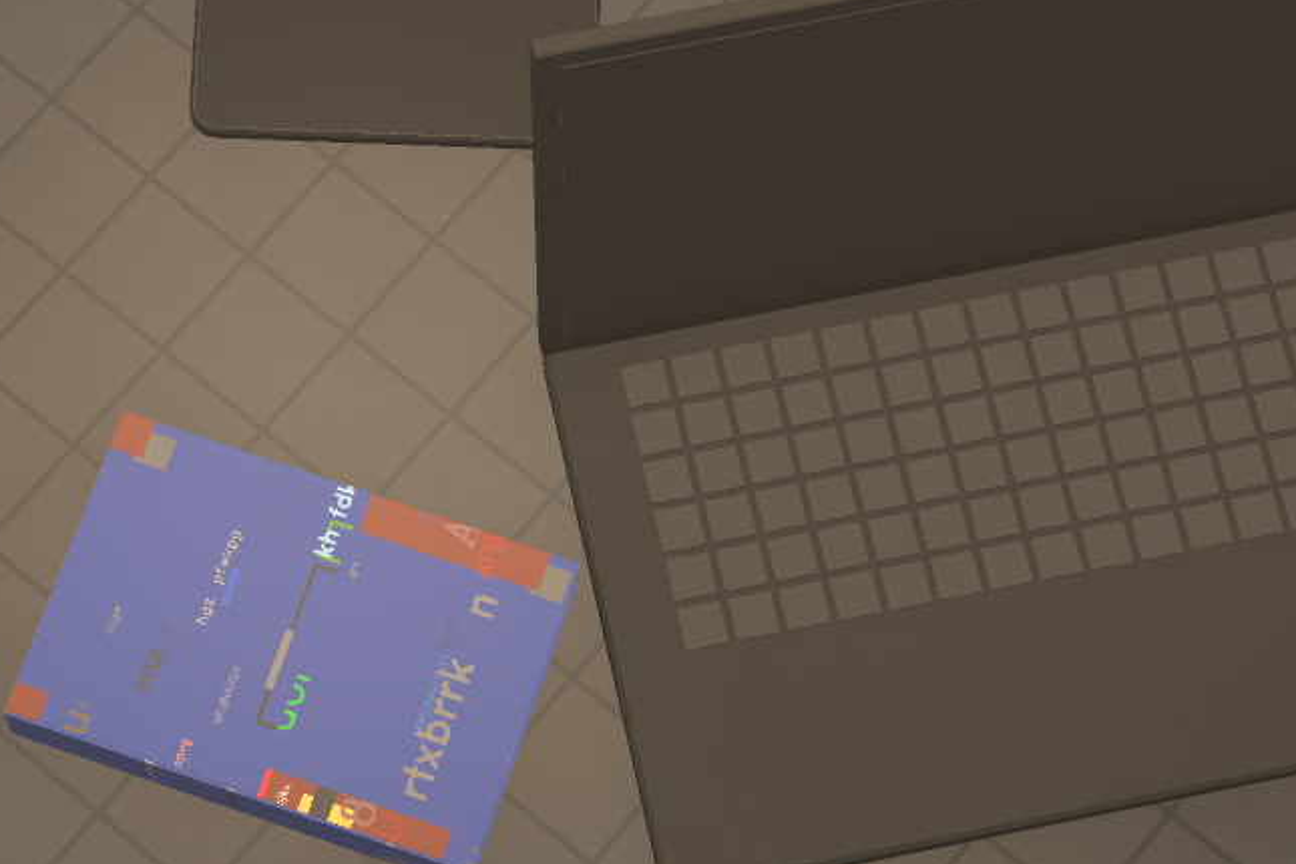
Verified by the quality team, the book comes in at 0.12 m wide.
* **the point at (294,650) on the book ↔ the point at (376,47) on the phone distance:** 0.24 m
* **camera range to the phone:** 1.6 m
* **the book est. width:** 0.12 m
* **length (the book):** 0.17 m
